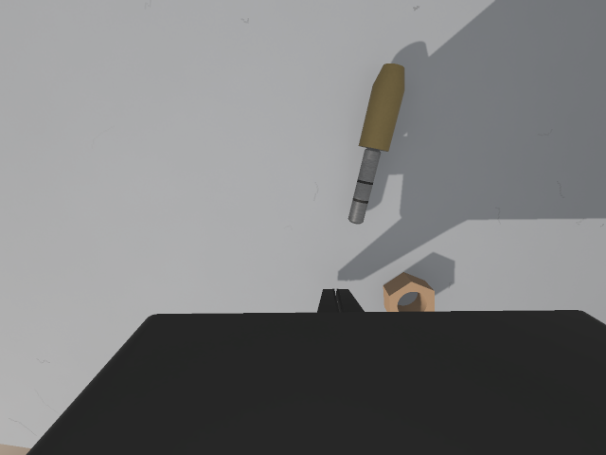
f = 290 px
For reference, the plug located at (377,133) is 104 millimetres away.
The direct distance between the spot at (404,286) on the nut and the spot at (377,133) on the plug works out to 64 millimetres.
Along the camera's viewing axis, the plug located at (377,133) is 104 millimetres out.
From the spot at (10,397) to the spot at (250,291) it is 142 millimetres.
